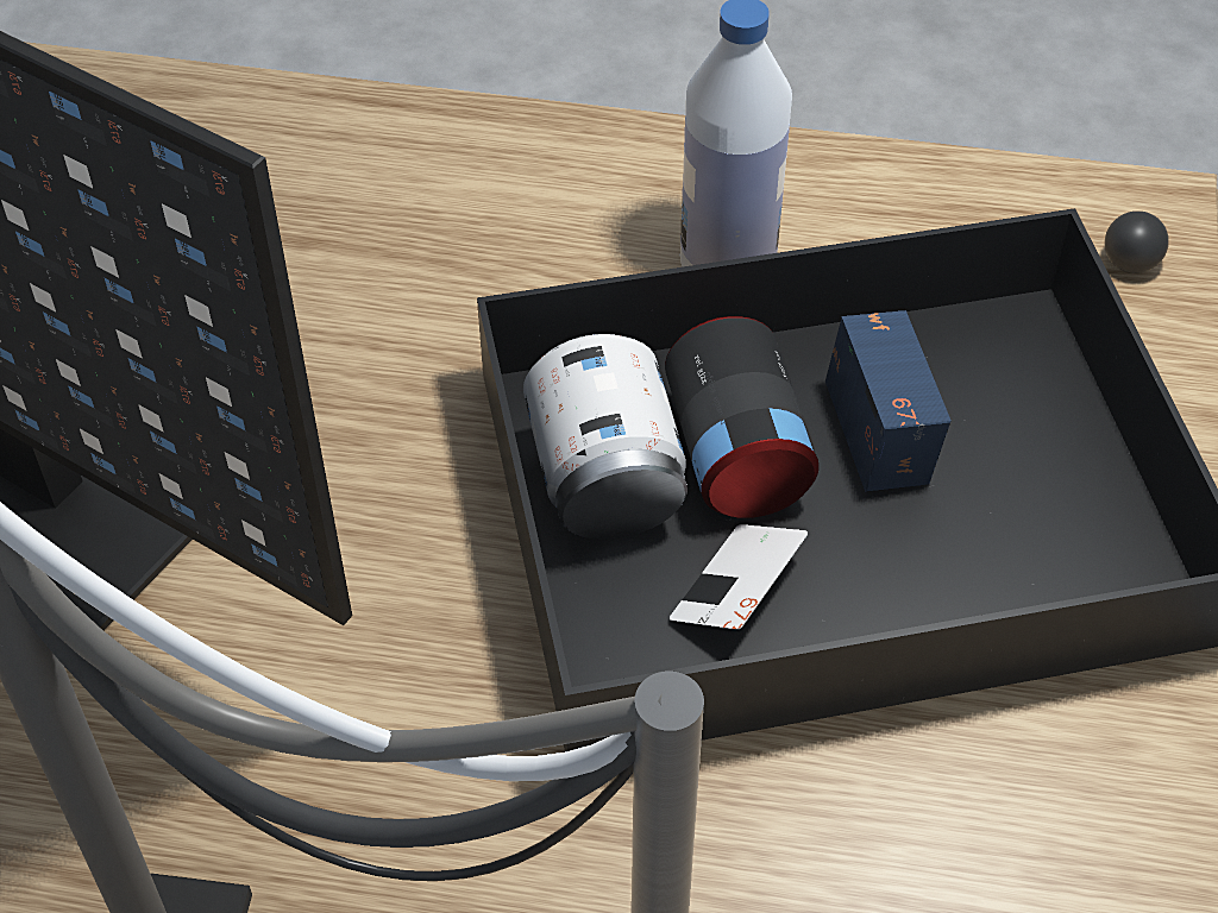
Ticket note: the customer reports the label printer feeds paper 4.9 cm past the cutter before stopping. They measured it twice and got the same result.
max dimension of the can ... 12.6 cm.
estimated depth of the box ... 117.4 cm.
